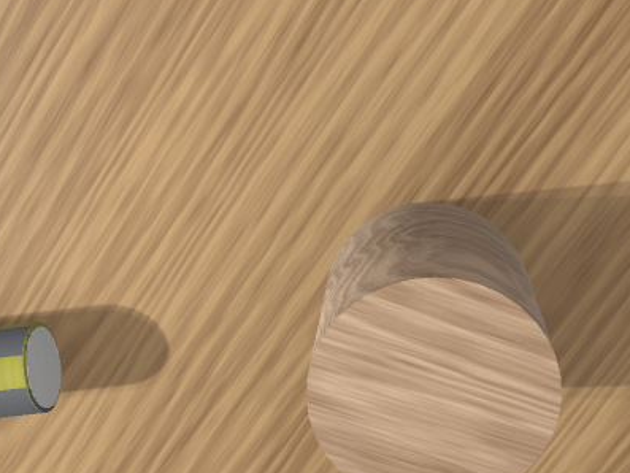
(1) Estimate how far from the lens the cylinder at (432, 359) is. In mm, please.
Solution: 160 millimetres
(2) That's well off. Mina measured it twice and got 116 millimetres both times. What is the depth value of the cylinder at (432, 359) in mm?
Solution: 116 millimetres
